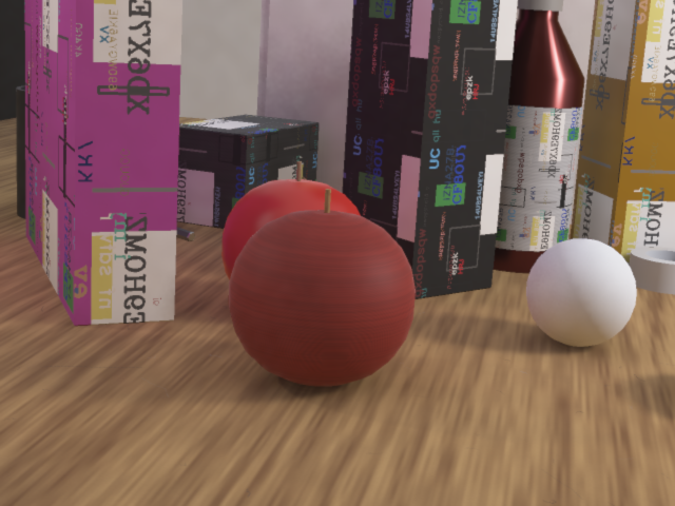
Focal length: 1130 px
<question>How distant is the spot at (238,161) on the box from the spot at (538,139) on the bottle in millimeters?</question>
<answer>214</answer>
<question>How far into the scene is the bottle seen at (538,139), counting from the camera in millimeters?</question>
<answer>709</answer>
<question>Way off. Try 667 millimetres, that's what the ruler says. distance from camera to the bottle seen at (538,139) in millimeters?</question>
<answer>667</answer>
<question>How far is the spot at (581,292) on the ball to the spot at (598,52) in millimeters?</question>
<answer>256</answer>
